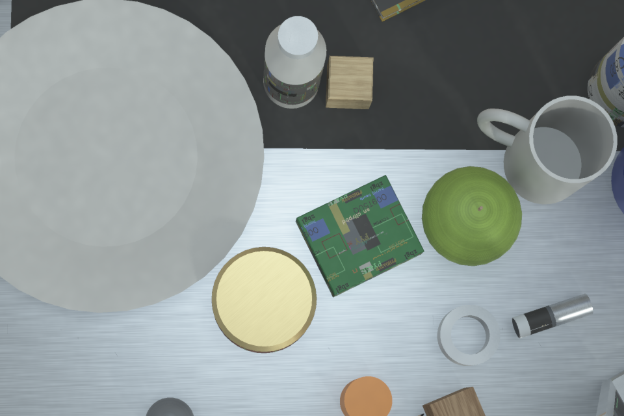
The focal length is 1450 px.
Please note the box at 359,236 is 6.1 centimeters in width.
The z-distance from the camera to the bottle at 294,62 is 79.9 centimeters.
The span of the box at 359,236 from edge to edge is 6.1 centimeters.
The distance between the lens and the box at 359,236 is 85.9 centimeters.
